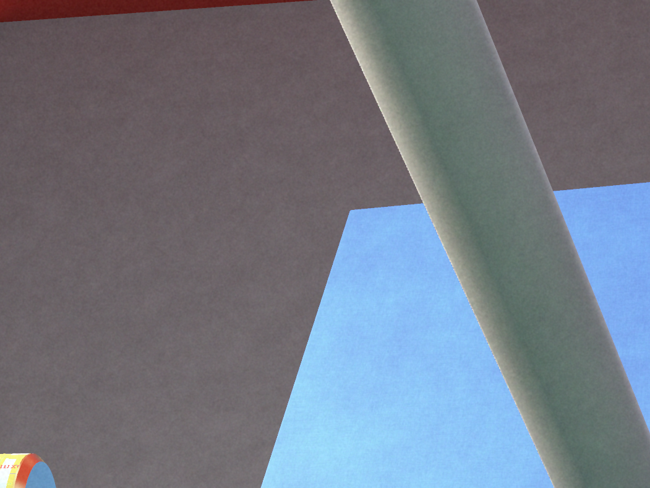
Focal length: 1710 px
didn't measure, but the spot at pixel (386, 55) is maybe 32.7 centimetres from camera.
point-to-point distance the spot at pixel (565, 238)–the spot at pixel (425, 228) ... 70.3 centimetres
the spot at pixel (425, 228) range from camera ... 143 centimetres
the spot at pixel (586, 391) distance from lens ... 75.8 centimetres
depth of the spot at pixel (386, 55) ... 65.4 centimetres
